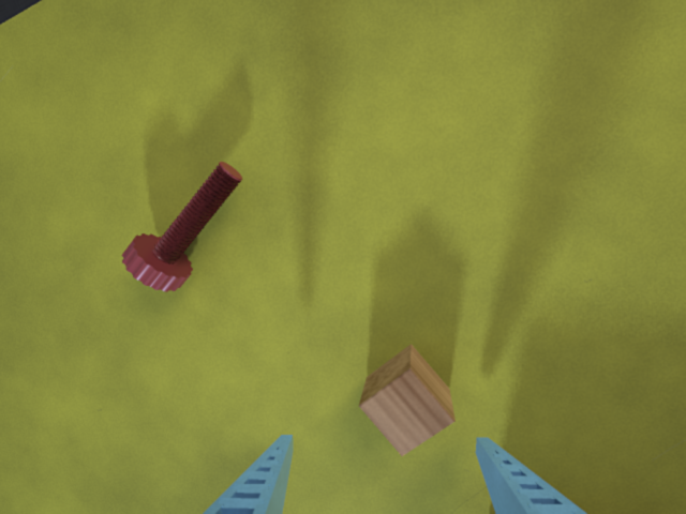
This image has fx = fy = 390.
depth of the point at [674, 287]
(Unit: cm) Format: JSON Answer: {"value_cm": 12.7}
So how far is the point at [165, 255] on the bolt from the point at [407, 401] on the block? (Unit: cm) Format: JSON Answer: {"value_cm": 10}
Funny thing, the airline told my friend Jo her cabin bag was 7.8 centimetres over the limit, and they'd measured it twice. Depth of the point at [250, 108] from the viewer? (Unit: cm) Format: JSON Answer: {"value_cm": 14.4}
